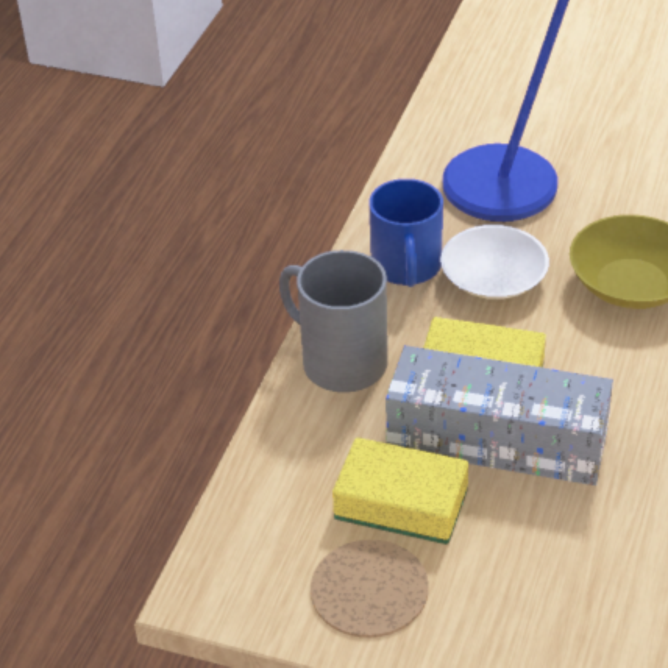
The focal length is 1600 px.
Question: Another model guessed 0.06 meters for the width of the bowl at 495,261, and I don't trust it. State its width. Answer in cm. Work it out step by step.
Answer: Depth ≈ 163.7 cm
Edge pixels: (442, 262), (547, 262)
Span in pixels = 547 - 442 = 105 px
Physical span = depth * span in pixels / focal length = 163.7 * 105 / 1600 = 10.7 cm
